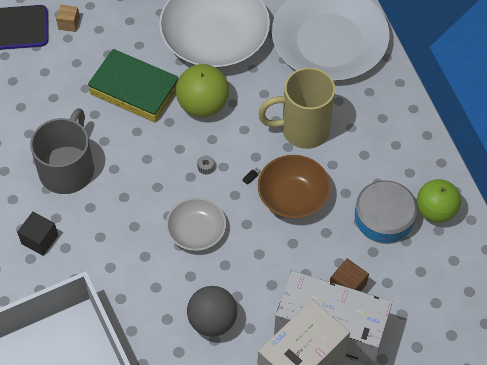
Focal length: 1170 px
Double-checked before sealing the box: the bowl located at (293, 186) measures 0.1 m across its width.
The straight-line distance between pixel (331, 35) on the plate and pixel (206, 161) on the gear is 0.29 m.
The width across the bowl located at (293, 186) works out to 0.1 m.
